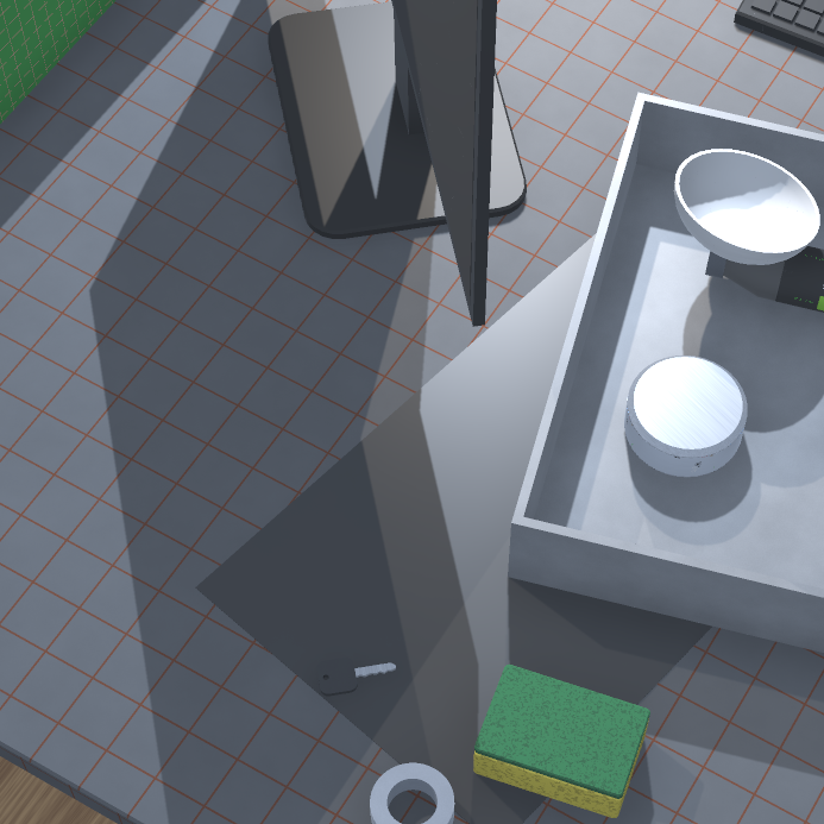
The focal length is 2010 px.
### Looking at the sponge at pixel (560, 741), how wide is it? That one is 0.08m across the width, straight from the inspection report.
0.08m

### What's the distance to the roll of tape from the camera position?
1.03m

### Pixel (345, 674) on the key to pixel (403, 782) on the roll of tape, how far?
0.07m

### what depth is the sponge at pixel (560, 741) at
1.03m

